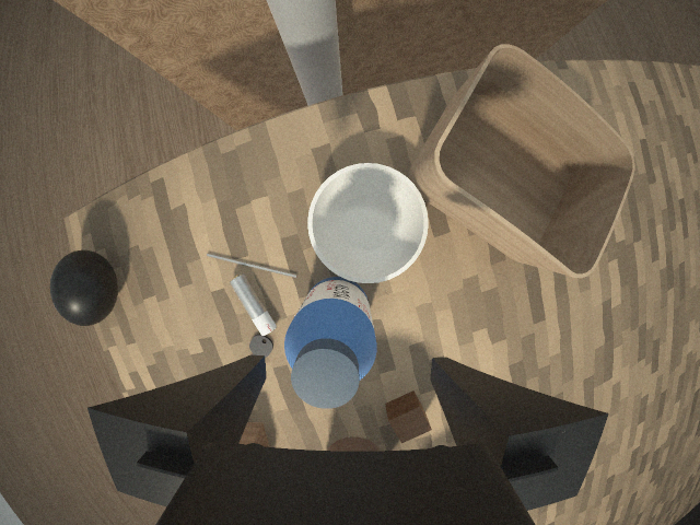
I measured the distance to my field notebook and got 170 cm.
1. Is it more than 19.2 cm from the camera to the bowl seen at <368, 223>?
yep
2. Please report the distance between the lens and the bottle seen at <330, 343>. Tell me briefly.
About 14.3 cm.
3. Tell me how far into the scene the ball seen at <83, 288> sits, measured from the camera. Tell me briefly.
The ball seen at <83, 288> sits about 20.3 cm away.
